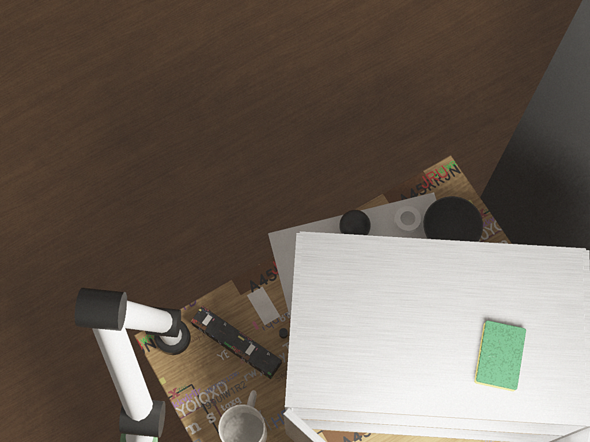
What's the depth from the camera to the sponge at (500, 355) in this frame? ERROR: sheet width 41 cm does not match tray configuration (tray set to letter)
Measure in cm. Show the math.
Real size ≈ 10.9 cm
Edge pixels: (495, 387), (505, 325)
Apparent size = √((505 - 495)² + (387 - 325)²) = 63 px
Focal length ≈ 1010 px
Distance from the camera = focal length · real size / apparent size = 1010 · 10.9 / 63 = 174.7 cm
